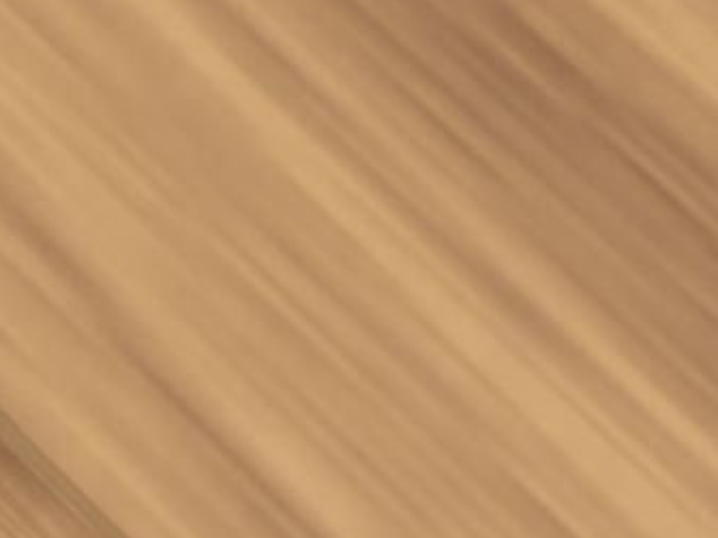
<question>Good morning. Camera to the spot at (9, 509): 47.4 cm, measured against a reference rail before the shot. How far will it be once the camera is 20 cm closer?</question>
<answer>27.4 cm</answer>
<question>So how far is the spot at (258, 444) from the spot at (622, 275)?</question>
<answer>roughly 3.2 cm</answer>
